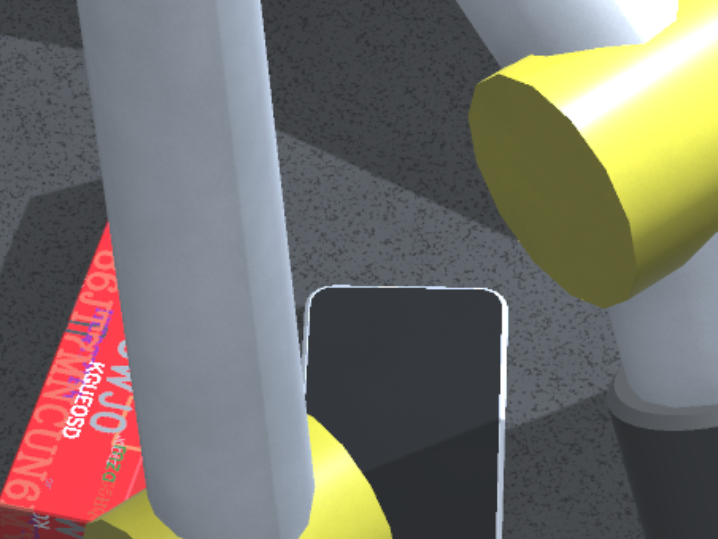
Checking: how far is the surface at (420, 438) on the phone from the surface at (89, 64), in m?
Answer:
around 0.38 meters
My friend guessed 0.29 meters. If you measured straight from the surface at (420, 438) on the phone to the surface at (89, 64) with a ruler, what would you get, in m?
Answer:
around 0.38 meters
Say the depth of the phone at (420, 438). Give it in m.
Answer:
around 2.04 meters
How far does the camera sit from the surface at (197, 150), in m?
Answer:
around 1.7 meters
